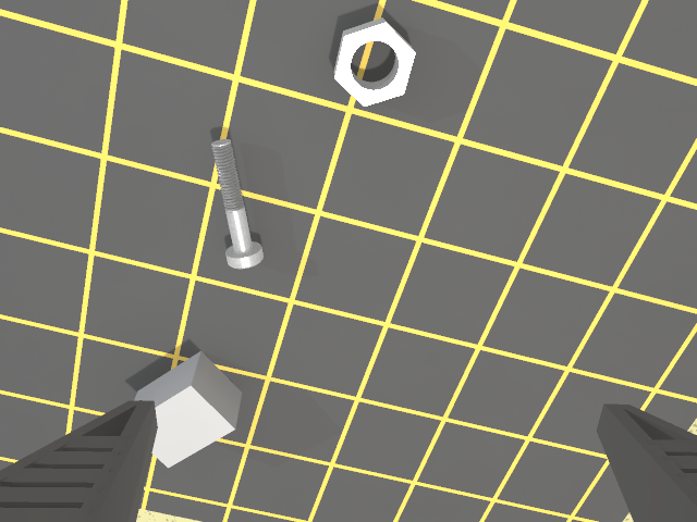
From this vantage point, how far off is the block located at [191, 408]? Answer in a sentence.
That's 11 inches.
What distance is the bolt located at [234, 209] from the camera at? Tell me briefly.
10 inches from the camera.
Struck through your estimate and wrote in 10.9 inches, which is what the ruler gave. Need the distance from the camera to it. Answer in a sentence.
That's given as 10.9 inches.
